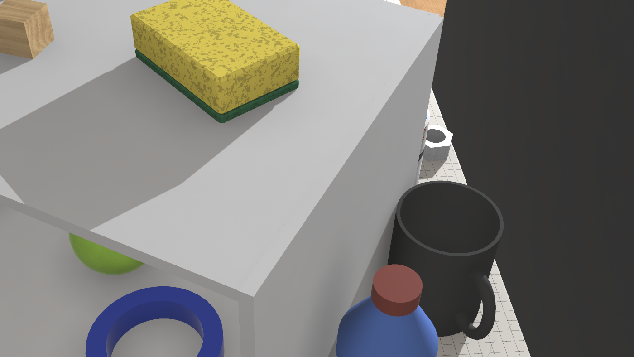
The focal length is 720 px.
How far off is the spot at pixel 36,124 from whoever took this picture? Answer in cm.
Its depth is about 42.2cm.
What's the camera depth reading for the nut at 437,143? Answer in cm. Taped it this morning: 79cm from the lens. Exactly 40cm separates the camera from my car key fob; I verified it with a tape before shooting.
You said it's 79cm.
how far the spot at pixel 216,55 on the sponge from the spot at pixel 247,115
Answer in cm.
It comes to 4cm.
